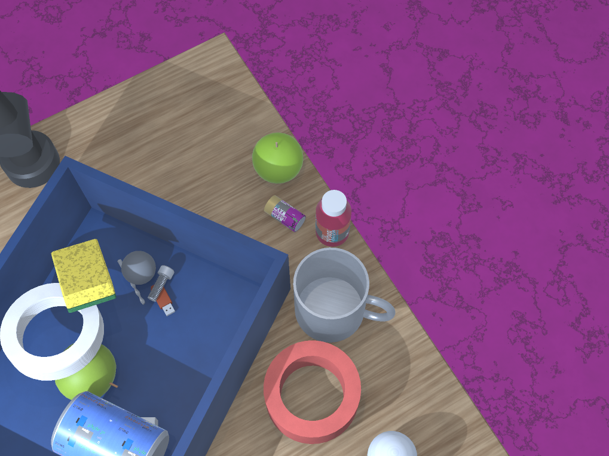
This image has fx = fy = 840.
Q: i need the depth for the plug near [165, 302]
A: 105 cm
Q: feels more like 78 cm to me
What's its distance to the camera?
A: 105 cm
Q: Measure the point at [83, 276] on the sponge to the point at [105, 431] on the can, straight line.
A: 17.6 cm
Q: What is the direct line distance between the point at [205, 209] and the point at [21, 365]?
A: 31.5 cm
